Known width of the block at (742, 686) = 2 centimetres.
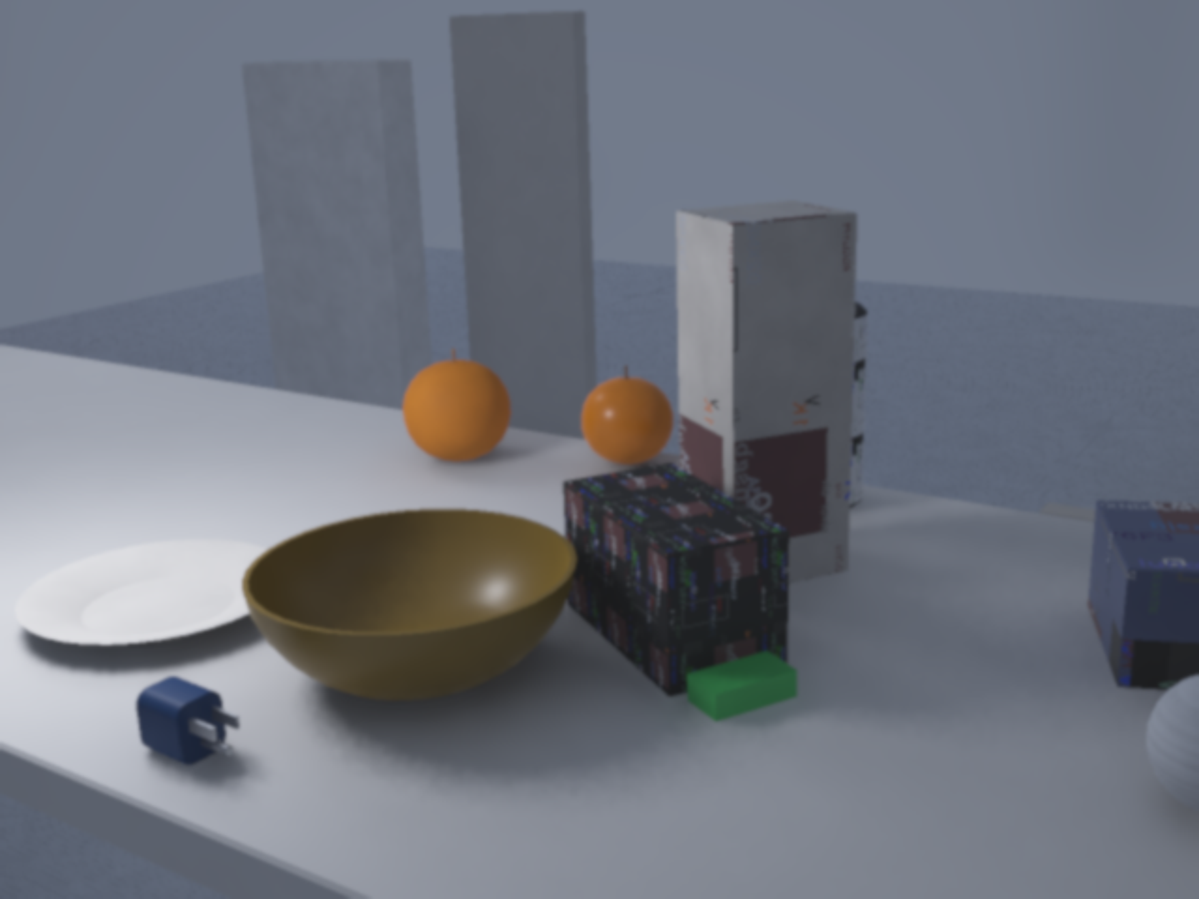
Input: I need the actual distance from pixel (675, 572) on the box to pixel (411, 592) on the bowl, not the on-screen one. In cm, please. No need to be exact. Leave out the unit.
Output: 14
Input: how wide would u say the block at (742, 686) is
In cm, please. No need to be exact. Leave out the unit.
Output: 2
